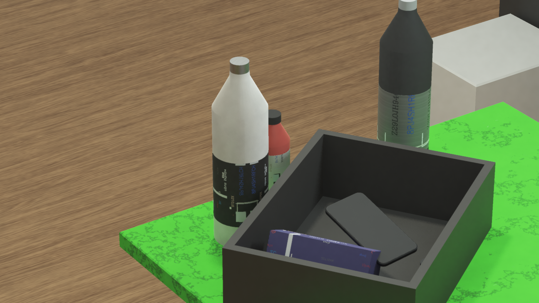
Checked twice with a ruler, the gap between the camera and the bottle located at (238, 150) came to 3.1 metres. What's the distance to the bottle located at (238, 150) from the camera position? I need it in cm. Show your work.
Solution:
Depth = 310.0 cm (as stated)
Answer: 310.0 cm
